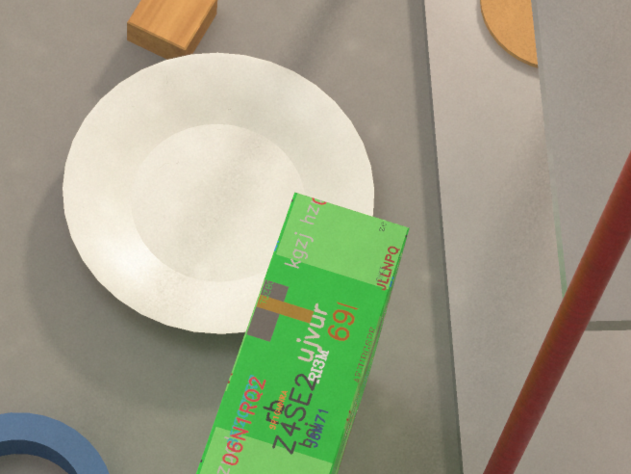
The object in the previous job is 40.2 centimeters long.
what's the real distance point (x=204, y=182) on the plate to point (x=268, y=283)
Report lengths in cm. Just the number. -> 25.4
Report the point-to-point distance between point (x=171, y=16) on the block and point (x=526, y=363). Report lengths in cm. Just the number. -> 30.1
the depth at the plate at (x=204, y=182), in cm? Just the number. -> 131.1
